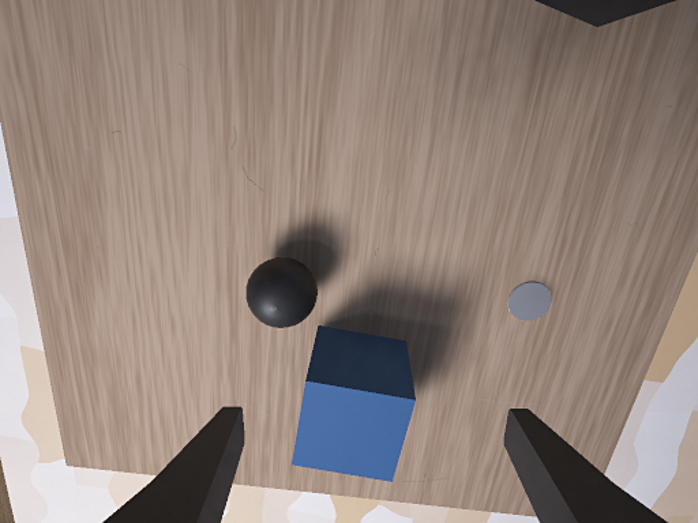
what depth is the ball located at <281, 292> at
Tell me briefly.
Estimated at 21.5 cm.
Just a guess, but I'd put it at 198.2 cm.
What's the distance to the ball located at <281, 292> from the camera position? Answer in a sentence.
Its depth is about 21.5 cm.
